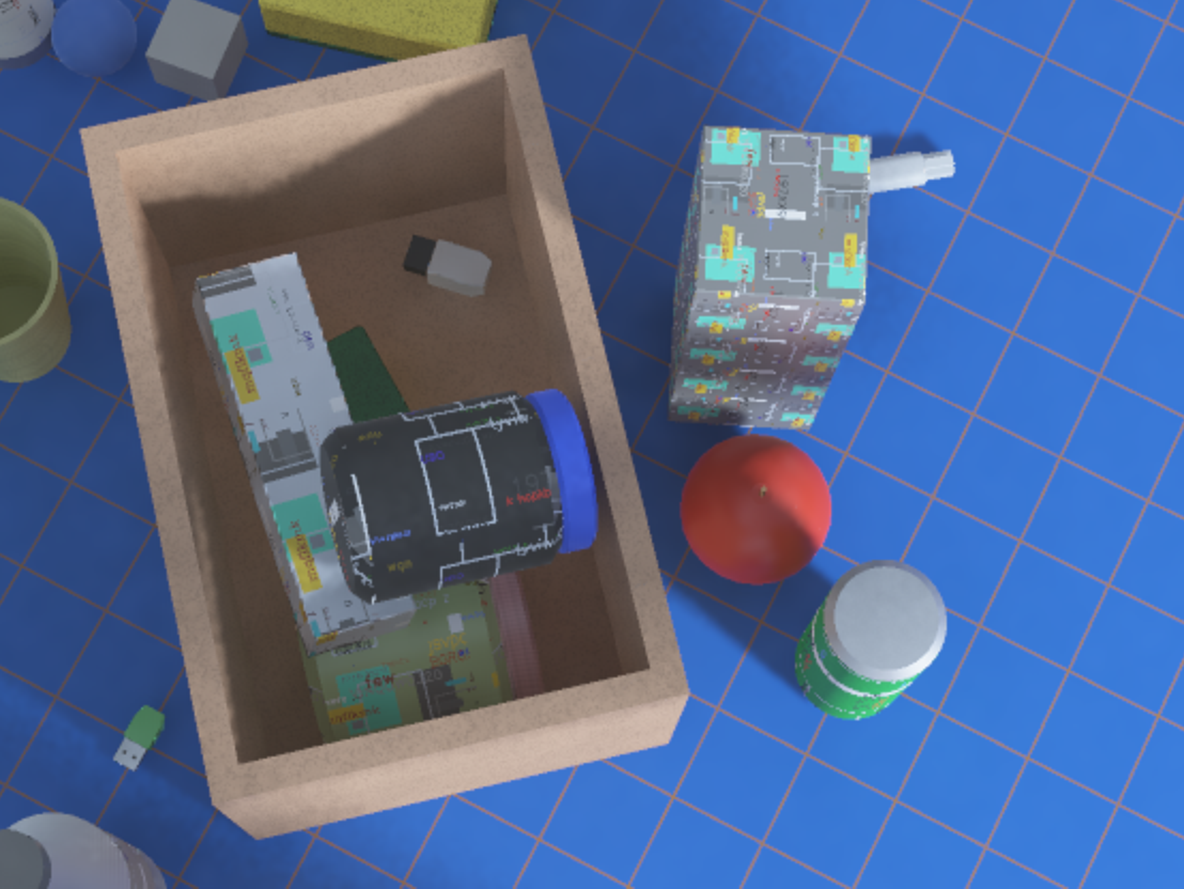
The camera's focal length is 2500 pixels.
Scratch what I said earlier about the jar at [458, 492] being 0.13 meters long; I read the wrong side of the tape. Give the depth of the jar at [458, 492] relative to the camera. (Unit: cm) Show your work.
Real size ≈ 11.1 cm
Opposite edges: (331, 520), (589, 462)
Size in pixels = √((589 − 331)² + (520 − 462)²) = 264 px
Depth = focal length × real size ÷ size in pixels = 2500 × 11.1 ÷ 264 = 105.1 cm
